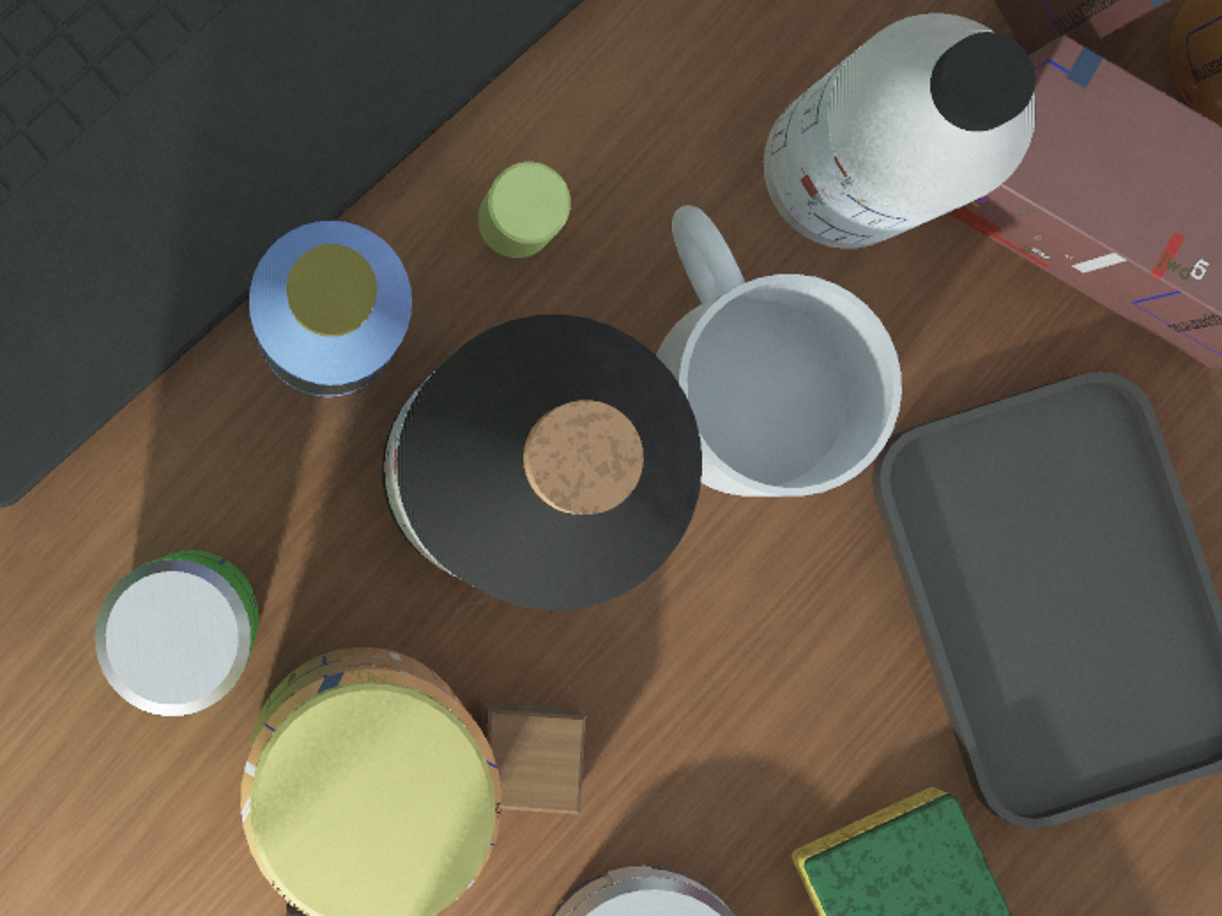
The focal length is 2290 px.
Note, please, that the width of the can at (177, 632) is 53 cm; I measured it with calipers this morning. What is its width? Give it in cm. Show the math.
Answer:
53 cm can't be right, so I'll go by the picture.
Depth: about 77.5 cm
Endpoints: (101, 606), (249, 655)
Span in pixels = sqrt((249 - 101)^2 + (655 - 606)^2) = 156 px
Physical span = depth * span in pixels / focal length = 77.5 * 156 / 2290 = 5.3 cm
